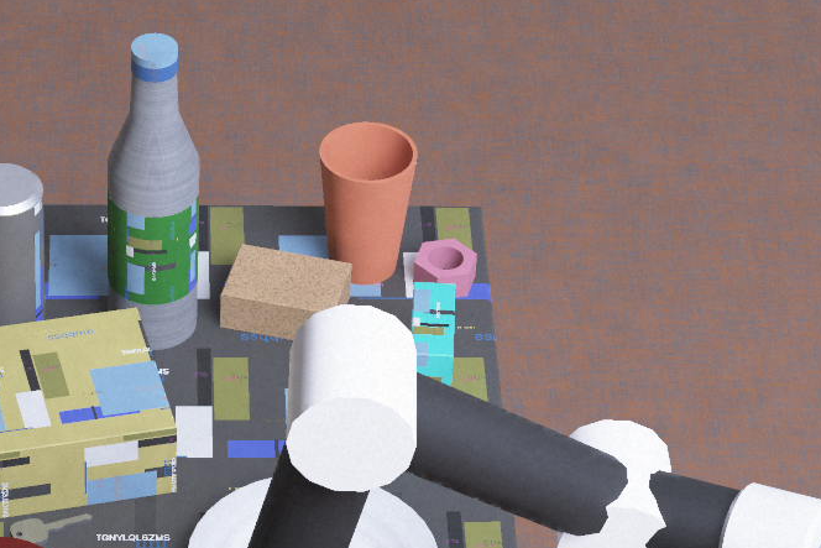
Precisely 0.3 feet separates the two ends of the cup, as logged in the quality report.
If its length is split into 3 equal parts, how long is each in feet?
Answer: 0.1
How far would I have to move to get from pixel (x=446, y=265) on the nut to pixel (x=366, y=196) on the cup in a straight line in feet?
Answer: 0.3
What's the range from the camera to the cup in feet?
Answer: 7.2
